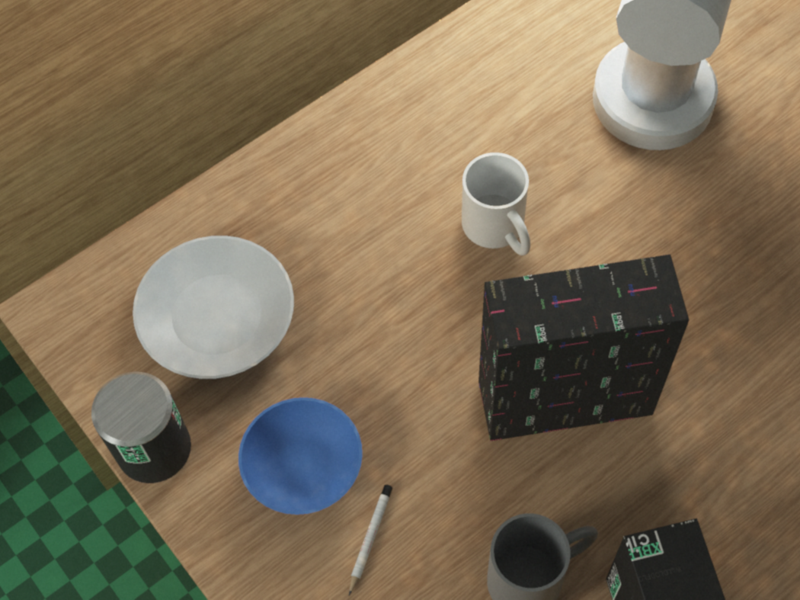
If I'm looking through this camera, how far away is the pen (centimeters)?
124
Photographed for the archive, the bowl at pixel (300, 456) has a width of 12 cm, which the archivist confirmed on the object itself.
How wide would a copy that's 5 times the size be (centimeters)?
60
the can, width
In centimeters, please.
7
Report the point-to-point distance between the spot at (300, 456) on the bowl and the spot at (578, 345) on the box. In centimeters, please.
33
